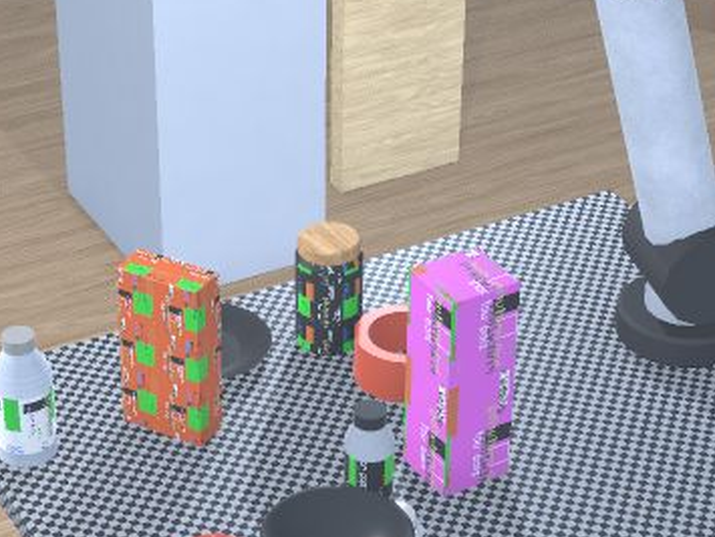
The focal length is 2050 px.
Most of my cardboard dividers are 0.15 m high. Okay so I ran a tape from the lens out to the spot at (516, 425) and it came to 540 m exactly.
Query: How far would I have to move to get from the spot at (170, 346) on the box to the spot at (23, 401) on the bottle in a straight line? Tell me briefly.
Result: Somewhere around 0.14 m.
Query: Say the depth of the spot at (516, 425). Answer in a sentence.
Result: It looks closer to 1.96 m, so I'd double-check that 540 m.
